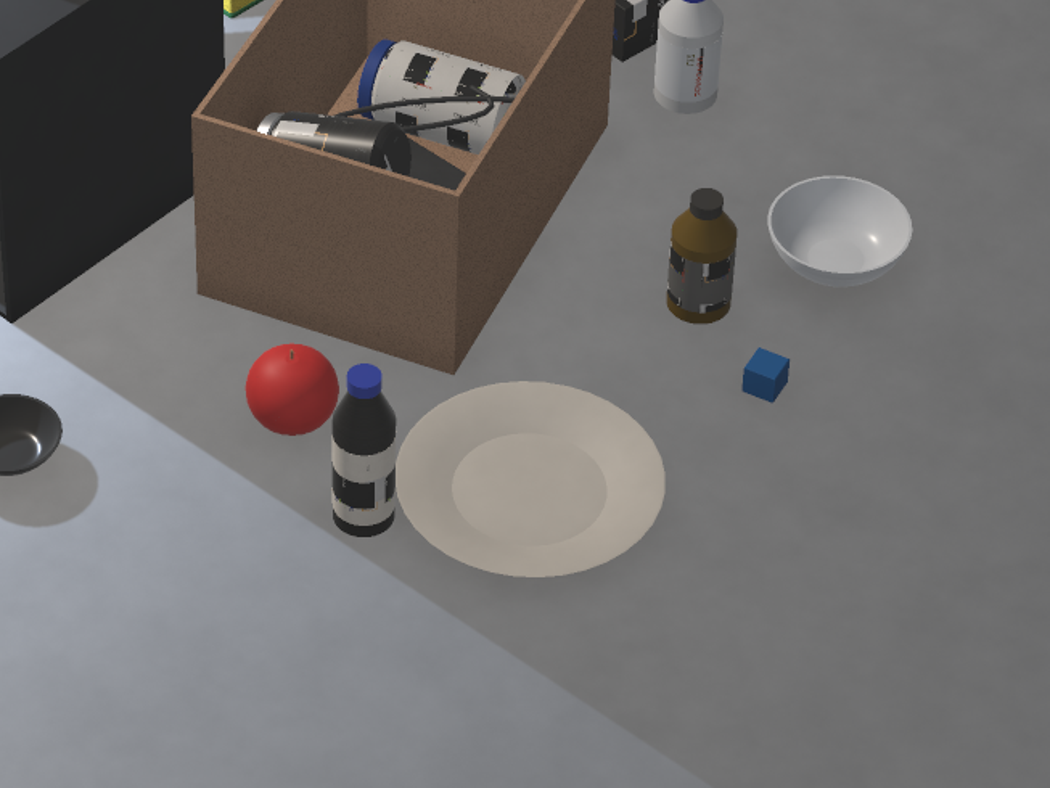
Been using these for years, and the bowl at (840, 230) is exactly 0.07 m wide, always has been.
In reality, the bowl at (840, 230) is 0.07 m wide.
